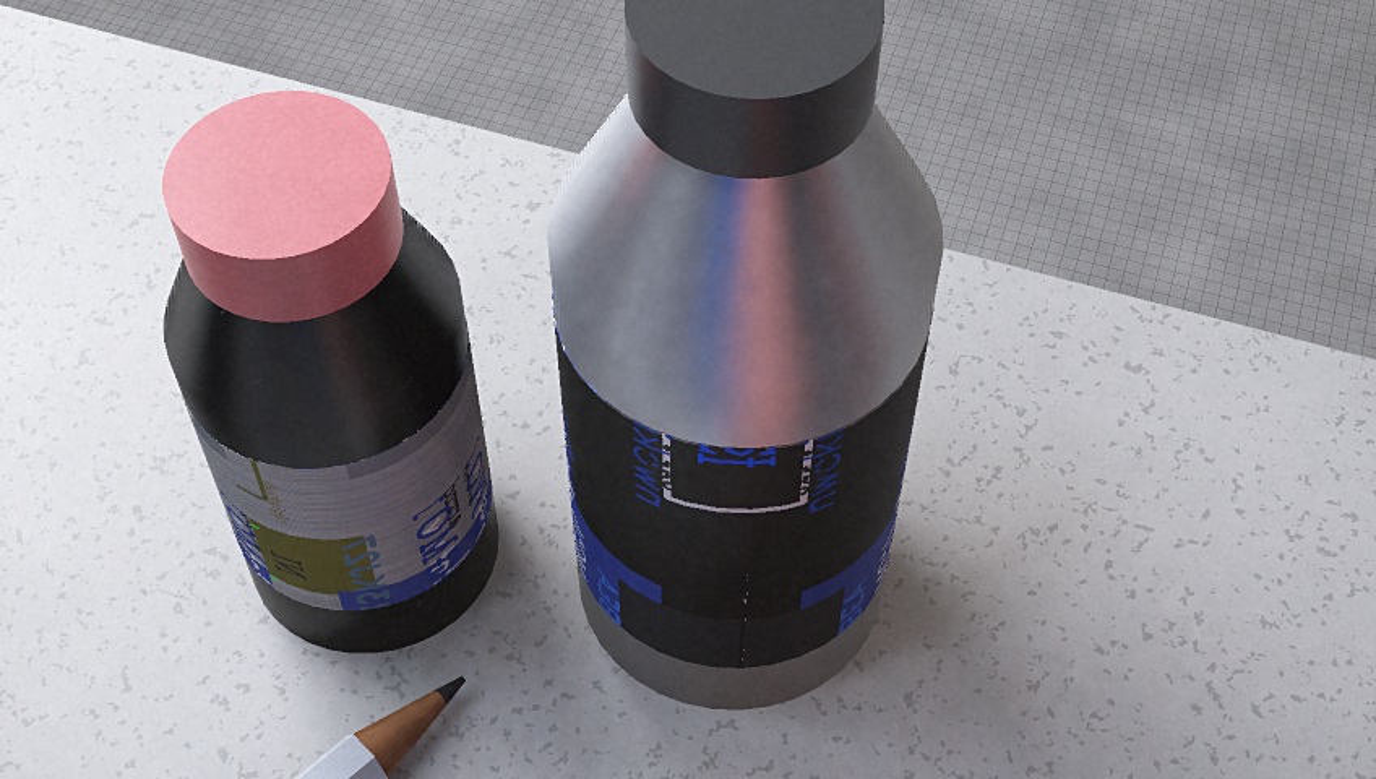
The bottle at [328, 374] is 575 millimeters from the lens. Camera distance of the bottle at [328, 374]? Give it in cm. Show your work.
Distance from the camera = 57.5 cm (given)
So the depth is 57.5 cm.
